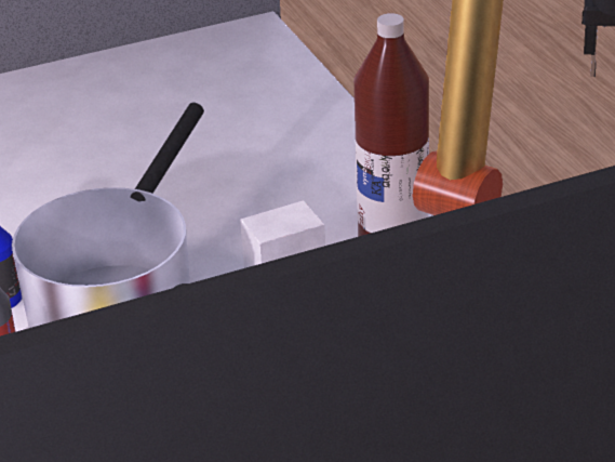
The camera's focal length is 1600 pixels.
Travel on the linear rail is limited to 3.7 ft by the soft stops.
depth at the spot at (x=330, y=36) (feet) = 14
